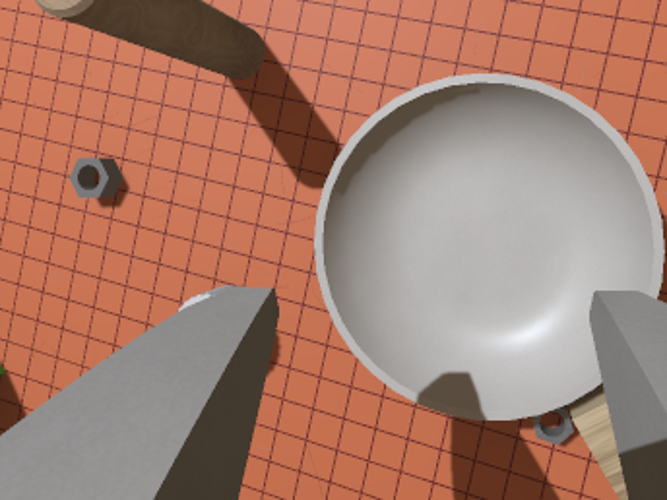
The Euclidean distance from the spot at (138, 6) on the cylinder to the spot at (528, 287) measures 0.149 m.
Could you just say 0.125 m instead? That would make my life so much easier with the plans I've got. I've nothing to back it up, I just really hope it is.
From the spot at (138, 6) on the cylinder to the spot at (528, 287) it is 0.149 m.
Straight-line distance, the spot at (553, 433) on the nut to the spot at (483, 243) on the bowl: 0.071 m.
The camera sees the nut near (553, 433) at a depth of 0.188 m.
